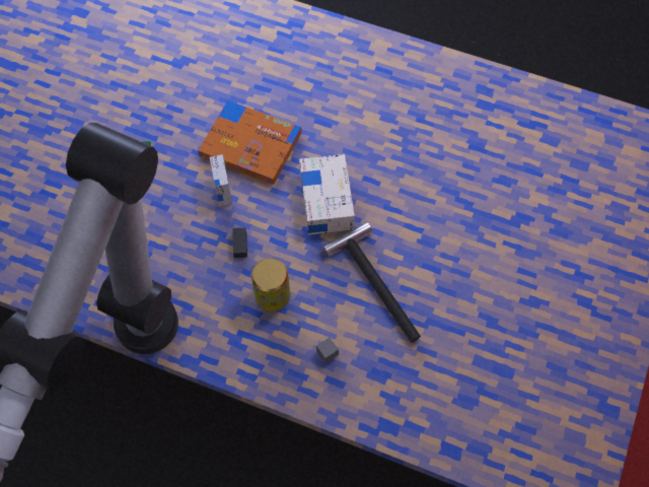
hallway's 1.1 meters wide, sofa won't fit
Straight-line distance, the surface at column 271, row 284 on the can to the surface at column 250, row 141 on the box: 0.4 meters.
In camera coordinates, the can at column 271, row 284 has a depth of 1.7 meters.
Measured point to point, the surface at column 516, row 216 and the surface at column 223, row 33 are 0.8 meters apart.
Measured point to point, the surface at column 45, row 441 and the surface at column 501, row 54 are 1.9 meters apart.
